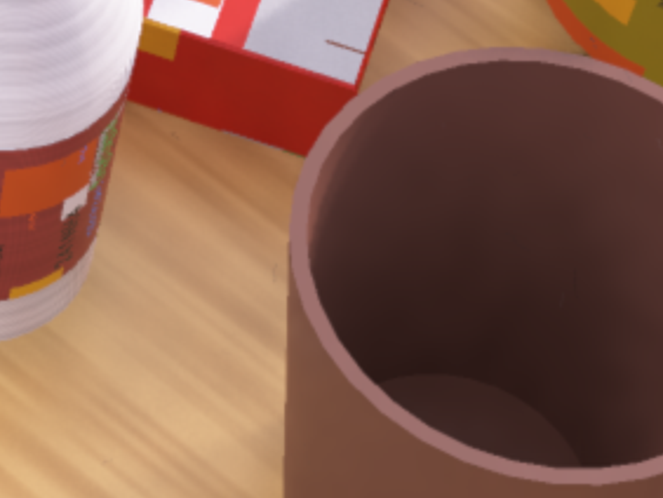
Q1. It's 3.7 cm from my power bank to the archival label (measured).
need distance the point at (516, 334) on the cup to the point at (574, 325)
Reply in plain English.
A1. The vector from the point at (516, 334) on the cup to the point at (574, 325) has a length of 1.4 cm.

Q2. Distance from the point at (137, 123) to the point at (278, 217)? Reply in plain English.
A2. The vector from the point at (278, 217) to the point at (137, 123) has a length of 3.5 cm.

